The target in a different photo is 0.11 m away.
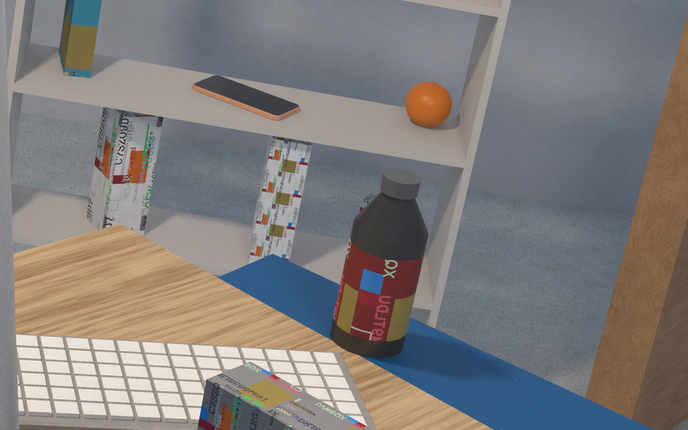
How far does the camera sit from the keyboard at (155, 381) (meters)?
1.47
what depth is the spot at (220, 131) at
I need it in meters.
4.14
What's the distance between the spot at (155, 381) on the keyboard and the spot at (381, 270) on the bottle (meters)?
0.21
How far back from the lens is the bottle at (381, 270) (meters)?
1.57
